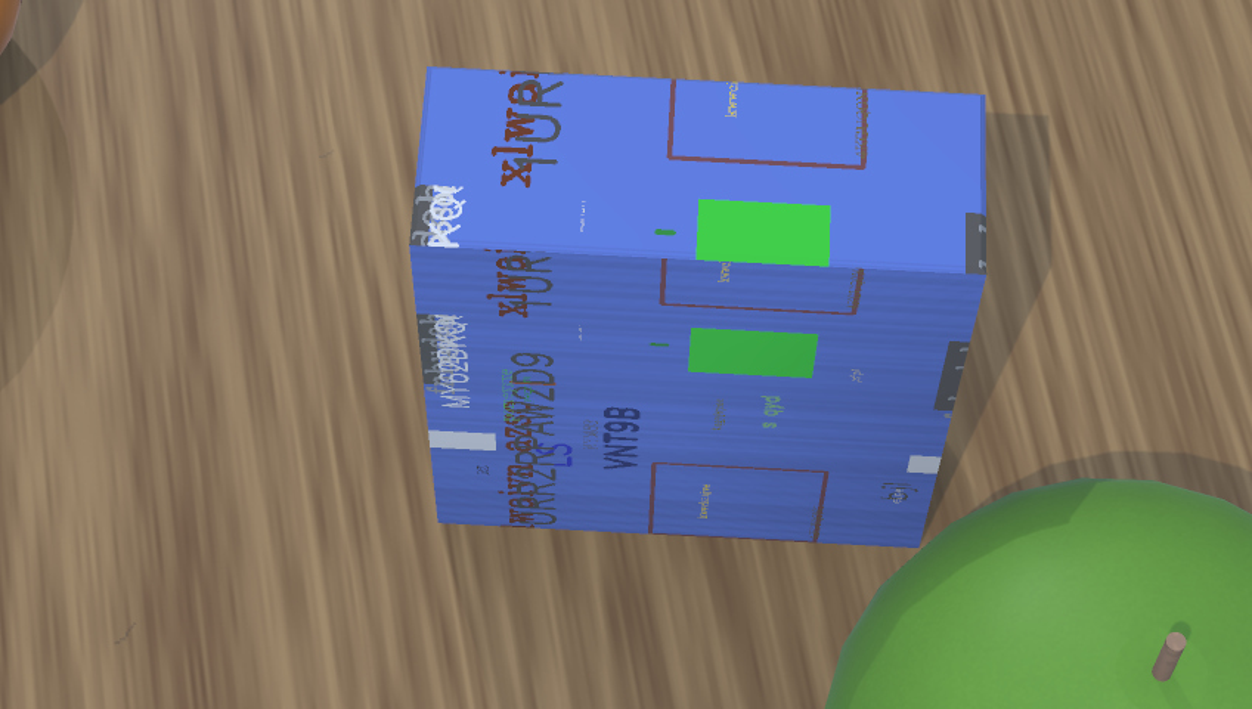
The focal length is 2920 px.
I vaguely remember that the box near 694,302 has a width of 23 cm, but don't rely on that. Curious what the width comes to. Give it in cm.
about 7.5 cm
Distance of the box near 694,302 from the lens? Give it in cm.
about 39.3 cm
